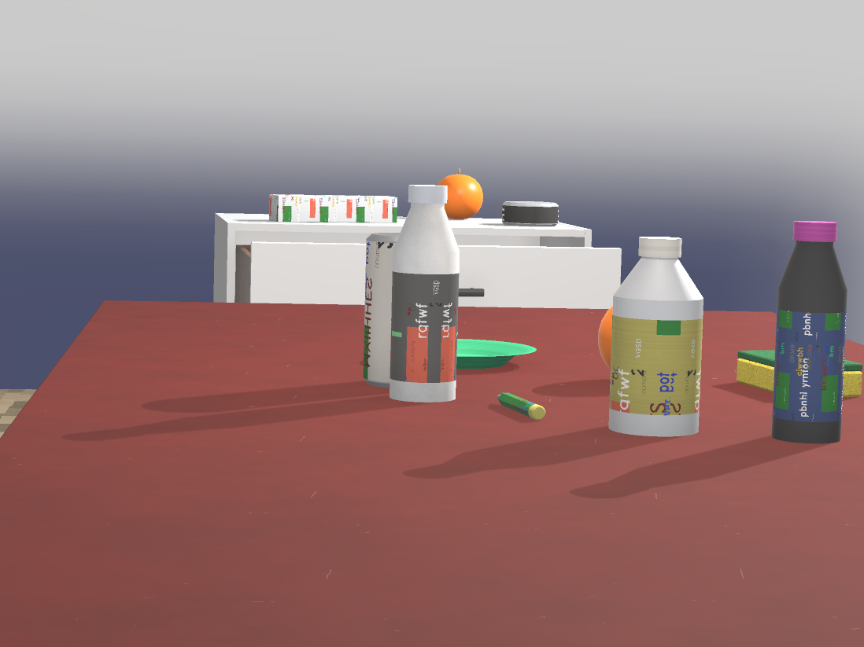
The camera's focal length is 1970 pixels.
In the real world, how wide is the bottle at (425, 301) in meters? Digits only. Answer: 0.05
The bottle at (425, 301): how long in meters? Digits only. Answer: 0.17
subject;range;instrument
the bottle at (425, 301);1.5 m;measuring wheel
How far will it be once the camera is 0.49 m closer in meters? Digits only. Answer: 1.01
